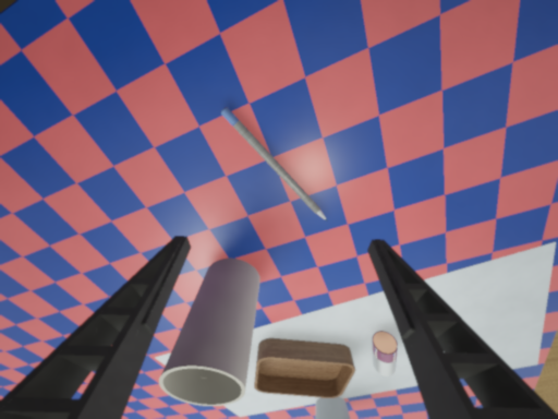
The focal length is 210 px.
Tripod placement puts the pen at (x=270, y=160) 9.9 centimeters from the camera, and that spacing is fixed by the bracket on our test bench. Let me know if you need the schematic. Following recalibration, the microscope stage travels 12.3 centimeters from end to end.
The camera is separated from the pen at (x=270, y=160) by 9.9 centimeters.
